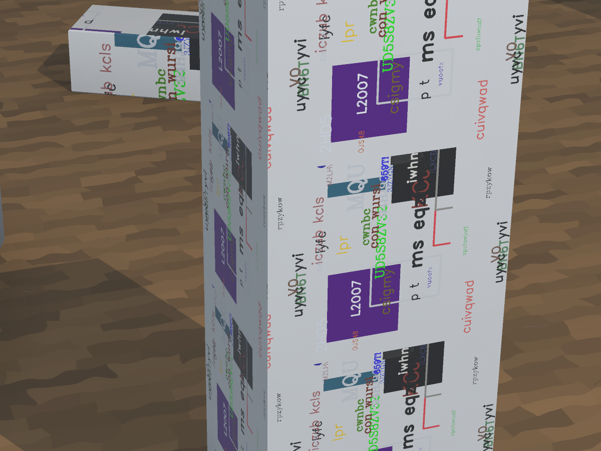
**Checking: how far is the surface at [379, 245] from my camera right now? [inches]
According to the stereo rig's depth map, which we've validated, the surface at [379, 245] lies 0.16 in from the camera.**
It looks closer to 17.2 in, so I'd double-check that 0.16 in.

